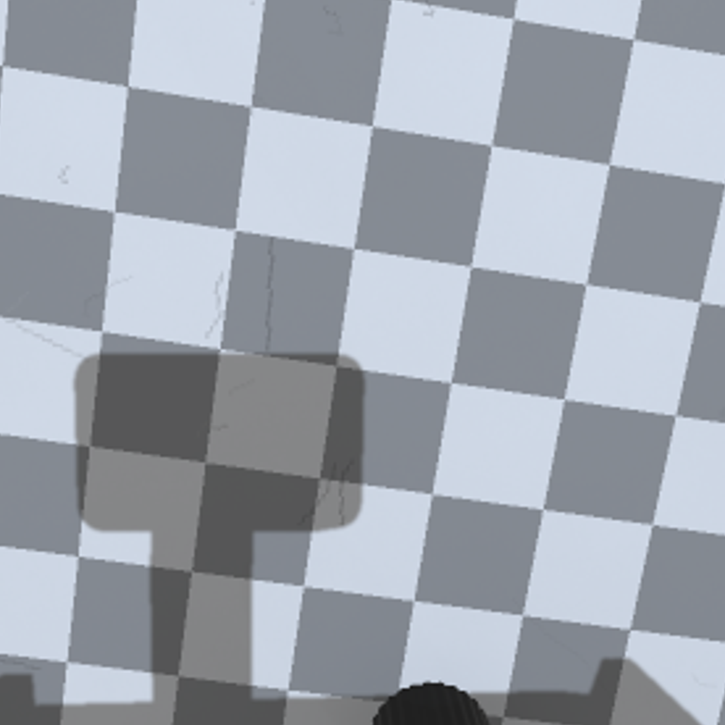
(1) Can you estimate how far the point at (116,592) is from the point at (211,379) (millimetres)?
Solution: Around 37 mm, point to point.
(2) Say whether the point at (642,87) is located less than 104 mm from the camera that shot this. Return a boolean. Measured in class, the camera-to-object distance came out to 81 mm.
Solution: true
